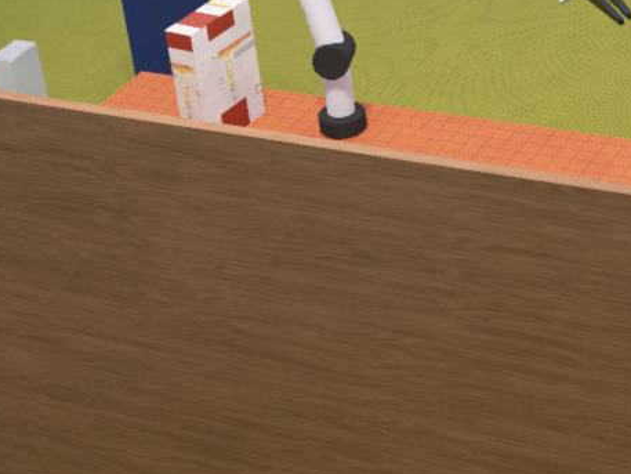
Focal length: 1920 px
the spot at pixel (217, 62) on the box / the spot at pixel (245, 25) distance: 0.09 m
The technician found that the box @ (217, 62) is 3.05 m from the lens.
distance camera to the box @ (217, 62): 3.05 m
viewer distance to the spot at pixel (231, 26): 3.06 m
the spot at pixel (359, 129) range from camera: 3.07 m
